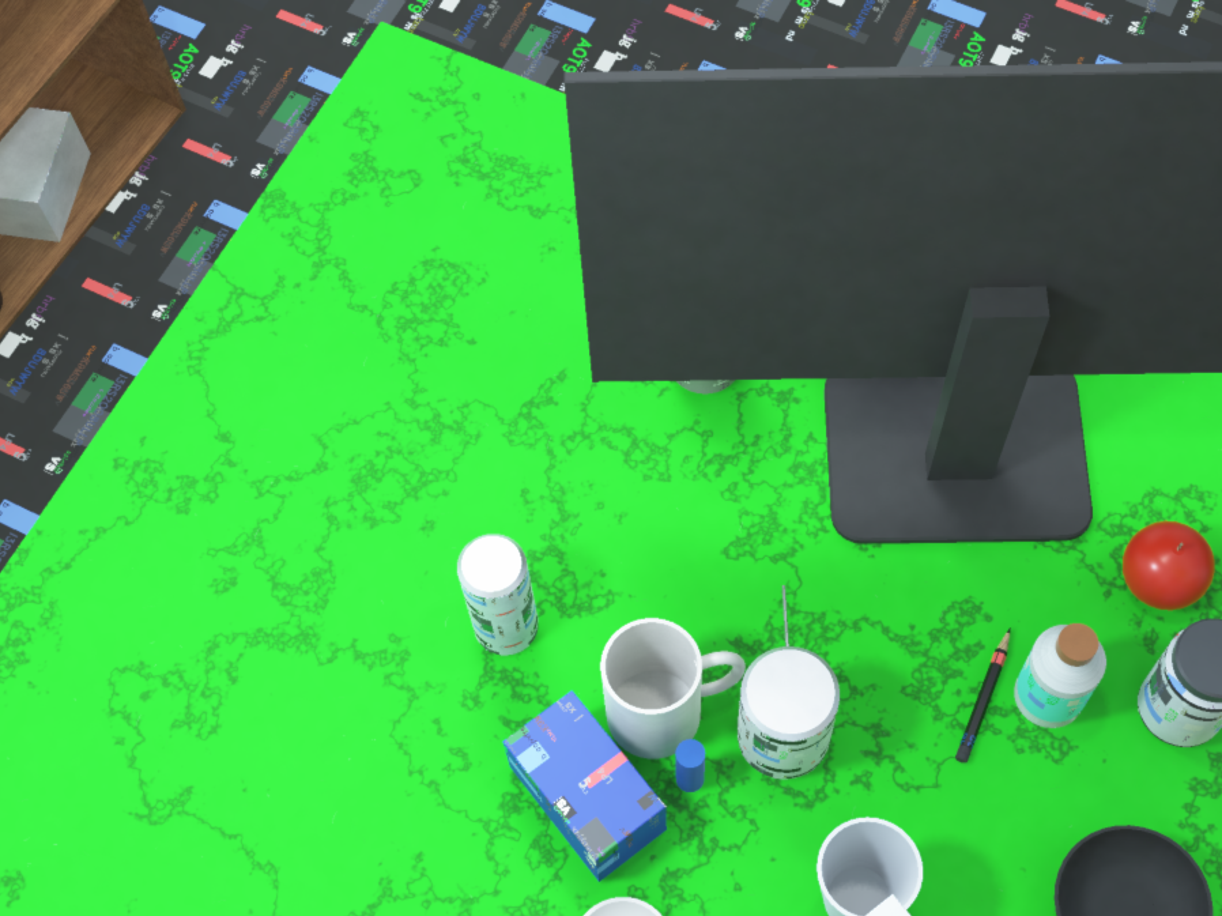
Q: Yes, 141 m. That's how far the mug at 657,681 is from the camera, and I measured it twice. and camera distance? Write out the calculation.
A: 141 m can't be right, so I'll go by the picture.
True size: about 9.1 cm
Edges: (608, 643), (700, 717)
Apparent size = sqrt((700 - 608)^2 + (717 - 643)^2) = 118 px
Focal length: about 1840 px
Distance = focal length * true size / apparent size = 1840 * 9.1 / 118 = 141.9 cm
